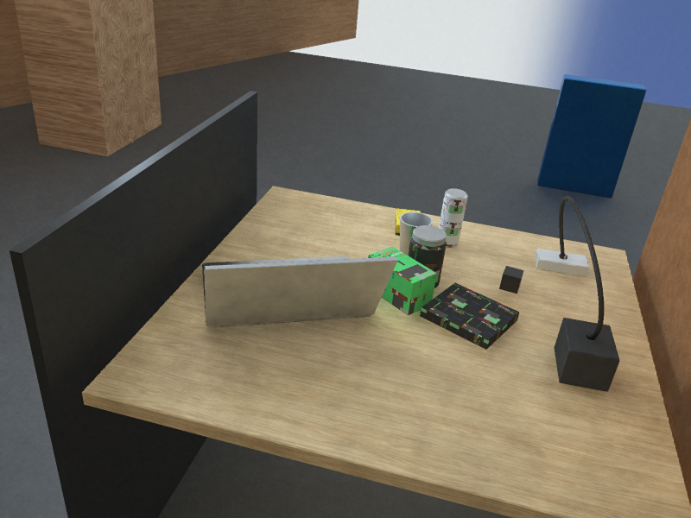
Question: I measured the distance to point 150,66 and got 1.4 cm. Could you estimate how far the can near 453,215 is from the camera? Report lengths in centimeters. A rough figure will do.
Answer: Around 147 cm.

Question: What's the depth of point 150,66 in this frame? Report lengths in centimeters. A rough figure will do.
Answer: About 365 cm, going by the photo. Is 1.4 cm a typo?

